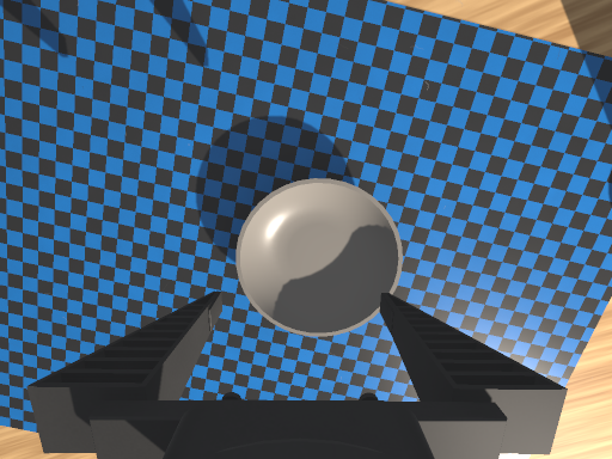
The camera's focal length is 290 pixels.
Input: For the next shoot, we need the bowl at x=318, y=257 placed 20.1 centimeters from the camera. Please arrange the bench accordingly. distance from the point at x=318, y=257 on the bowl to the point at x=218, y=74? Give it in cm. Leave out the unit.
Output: 14.9
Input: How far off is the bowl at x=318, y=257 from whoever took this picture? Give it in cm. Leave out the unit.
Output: 22.6
